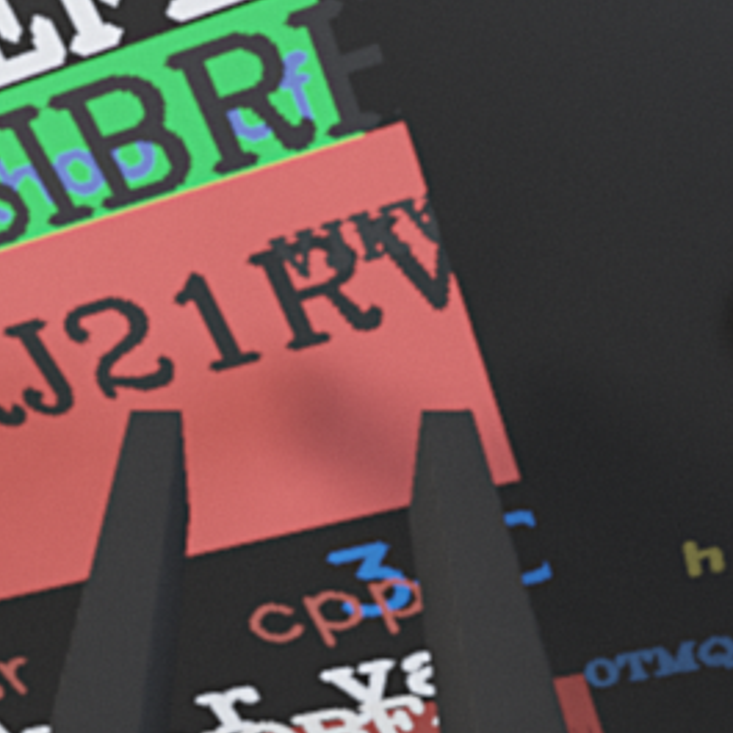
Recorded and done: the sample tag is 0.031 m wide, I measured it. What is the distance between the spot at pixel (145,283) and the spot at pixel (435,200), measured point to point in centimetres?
Straight-line distance, the spot at pixel (145,283) to the spot at pixel (435,200): 4.6 centimetres.
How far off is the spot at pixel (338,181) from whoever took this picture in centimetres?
The spot at pixel (338,181) sits 13.3 centimetres from the camera.
